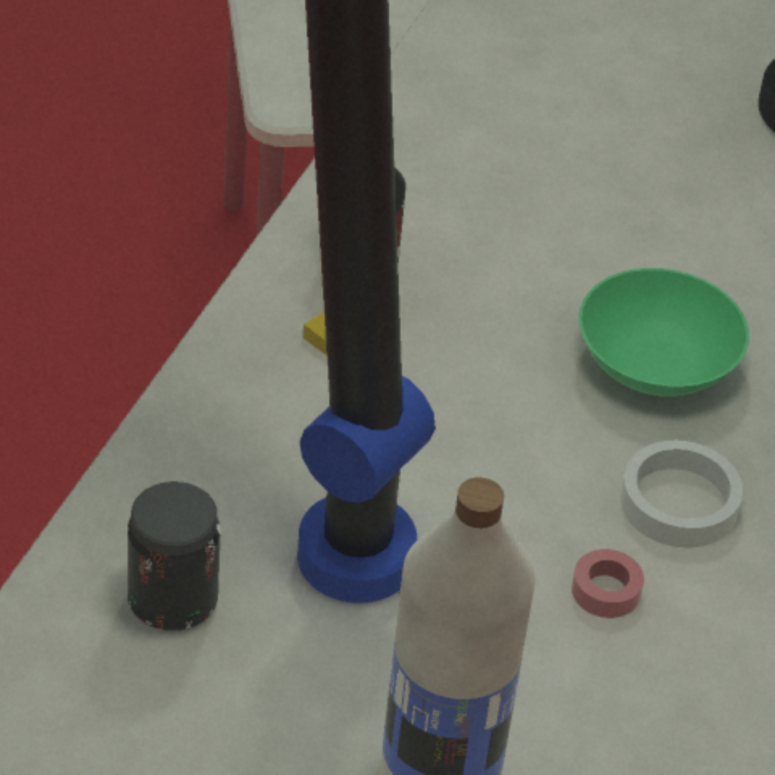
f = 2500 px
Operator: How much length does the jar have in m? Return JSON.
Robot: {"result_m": 0.12}
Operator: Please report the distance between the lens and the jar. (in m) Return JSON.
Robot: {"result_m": 1.84}
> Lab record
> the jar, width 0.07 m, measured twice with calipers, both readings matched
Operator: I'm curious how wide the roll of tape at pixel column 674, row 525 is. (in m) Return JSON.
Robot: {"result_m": 0.1}
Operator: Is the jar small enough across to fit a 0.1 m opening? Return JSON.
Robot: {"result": true}
